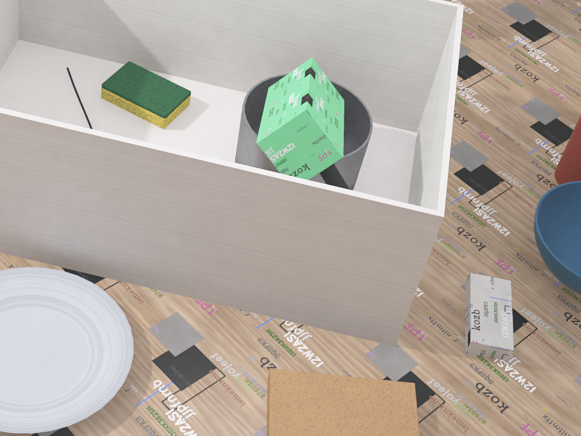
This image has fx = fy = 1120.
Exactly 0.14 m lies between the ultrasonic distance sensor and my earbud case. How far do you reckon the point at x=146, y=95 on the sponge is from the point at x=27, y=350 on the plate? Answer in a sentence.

The distance from the point at x=146, y=95 on the sponge to the point at x=27, y=350 on the plate is 0.44 m.

